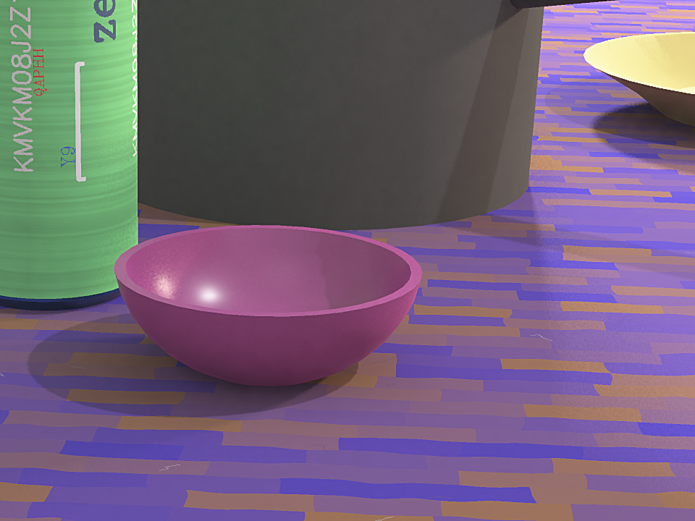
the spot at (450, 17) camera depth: 61cm.
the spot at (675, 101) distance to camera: 77.5cm.
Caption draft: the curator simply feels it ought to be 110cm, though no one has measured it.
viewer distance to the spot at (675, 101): 77.5cm.
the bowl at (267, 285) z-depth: 51.9cm.
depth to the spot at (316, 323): 44.9cm.
